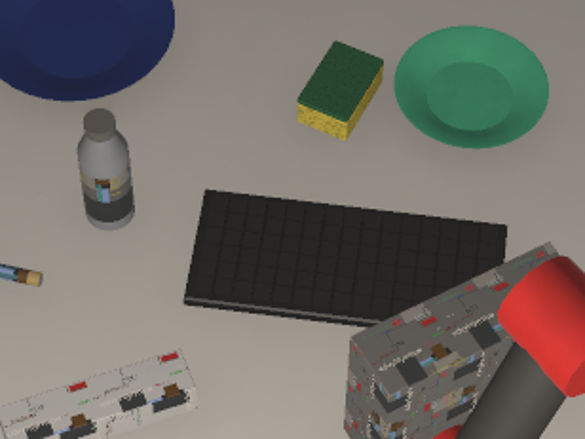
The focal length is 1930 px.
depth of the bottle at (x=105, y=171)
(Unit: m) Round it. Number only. 1.8
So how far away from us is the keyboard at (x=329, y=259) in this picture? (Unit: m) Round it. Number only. 1.9
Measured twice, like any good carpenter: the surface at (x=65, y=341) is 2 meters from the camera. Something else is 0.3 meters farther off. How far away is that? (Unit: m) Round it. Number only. 2.3
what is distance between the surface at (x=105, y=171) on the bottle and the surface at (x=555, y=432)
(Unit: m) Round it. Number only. 0.5
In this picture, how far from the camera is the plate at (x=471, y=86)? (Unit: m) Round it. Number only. 2.2
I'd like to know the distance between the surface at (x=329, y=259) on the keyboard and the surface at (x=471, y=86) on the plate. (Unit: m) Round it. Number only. 0.3
